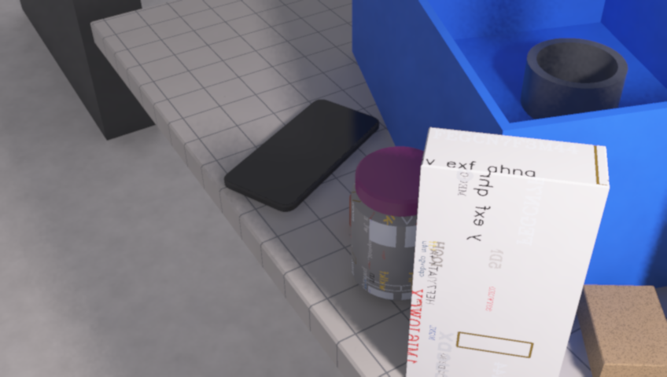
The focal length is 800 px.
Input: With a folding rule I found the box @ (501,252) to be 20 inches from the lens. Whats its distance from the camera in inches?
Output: 20 inches
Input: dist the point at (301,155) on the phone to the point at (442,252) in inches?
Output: roughly 12.8 inches
